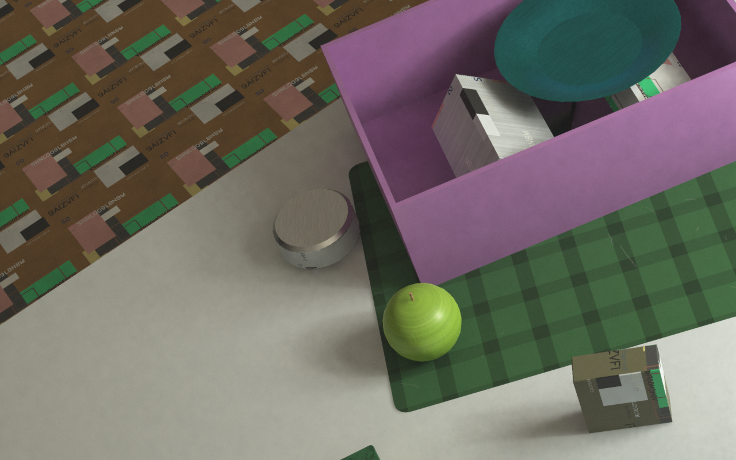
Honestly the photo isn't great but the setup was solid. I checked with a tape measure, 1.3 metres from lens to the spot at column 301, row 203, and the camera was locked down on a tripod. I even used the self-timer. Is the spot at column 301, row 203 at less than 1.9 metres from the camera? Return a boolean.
true

